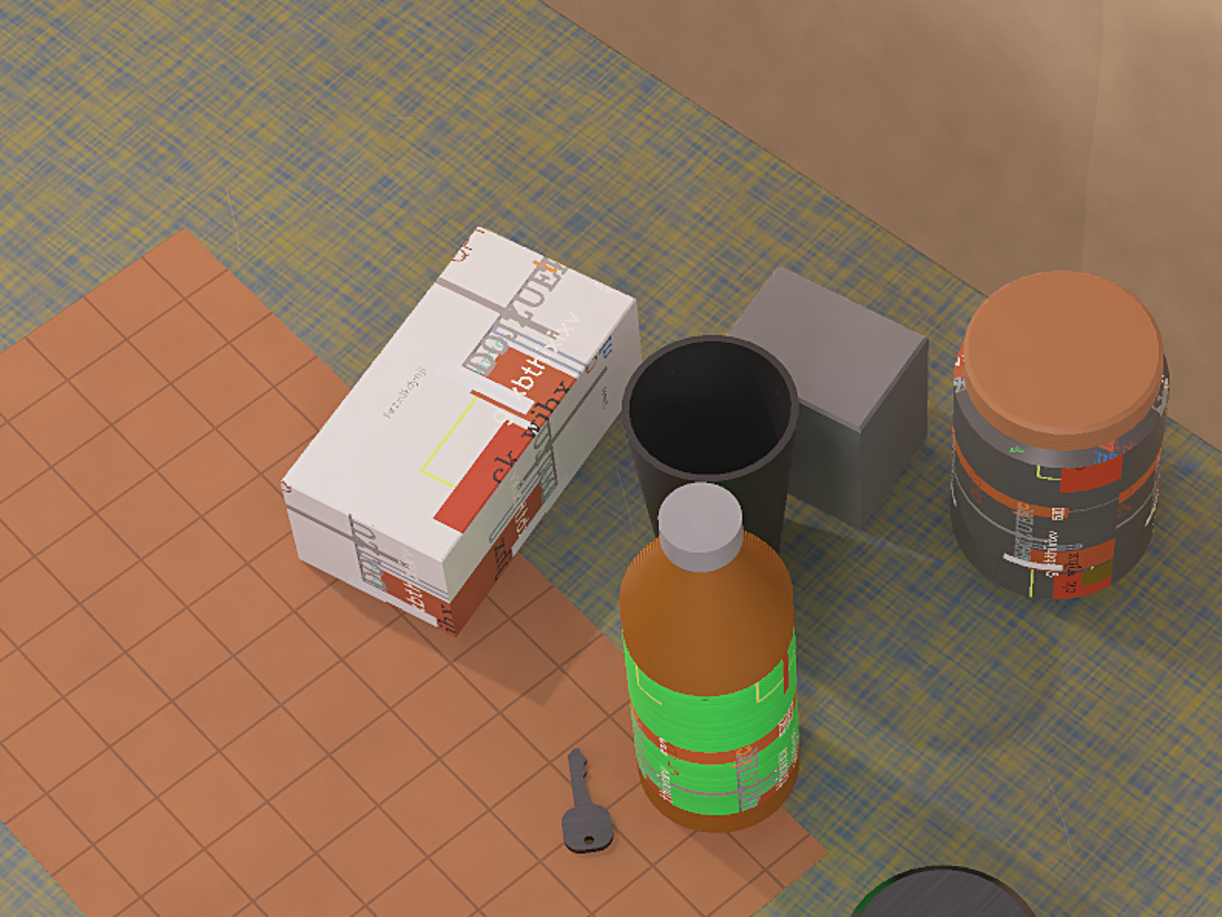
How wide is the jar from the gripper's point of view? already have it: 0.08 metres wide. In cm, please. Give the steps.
True size = 8.0 cm (from the question)
Answer: 8.0 cm
